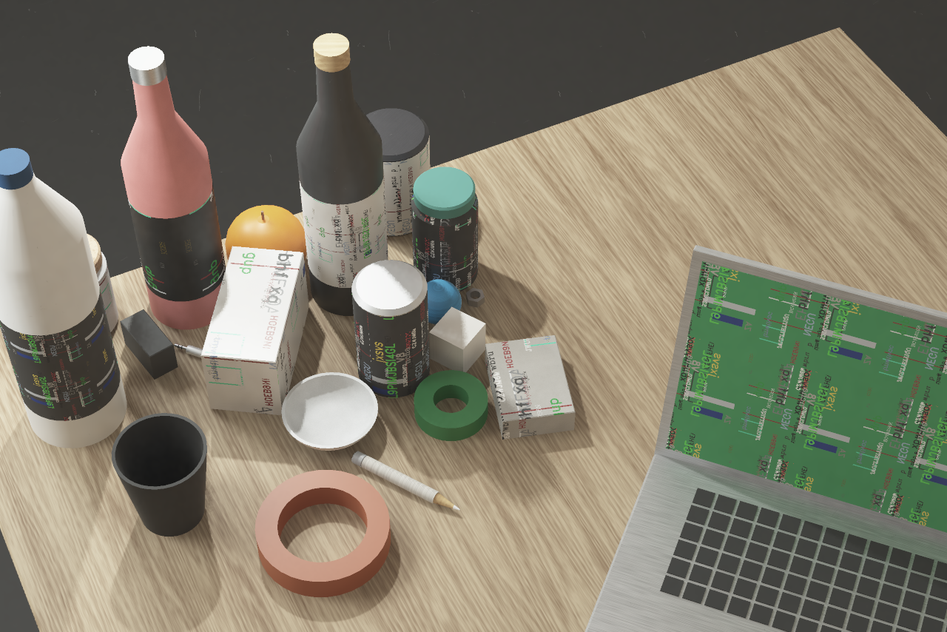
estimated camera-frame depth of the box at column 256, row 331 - 155 cm.
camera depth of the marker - 153 cm.
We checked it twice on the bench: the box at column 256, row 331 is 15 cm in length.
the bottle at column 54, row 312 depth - 141 cm.
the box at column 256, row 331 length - 15 cm.
